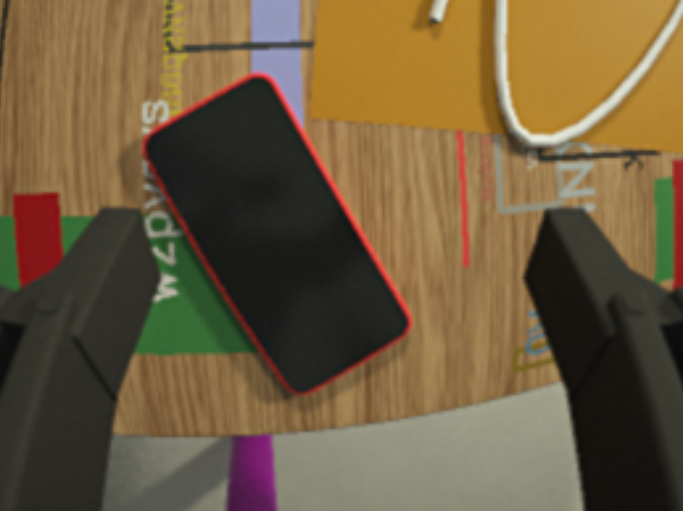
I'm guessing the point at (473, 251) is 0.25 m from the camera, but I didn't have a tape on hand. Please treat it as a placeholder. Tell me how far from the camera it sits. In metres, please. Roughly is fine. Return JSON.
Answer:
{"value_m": 0.23}
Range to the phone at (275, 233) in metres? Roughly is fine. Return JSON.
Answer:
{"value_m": 0.2}
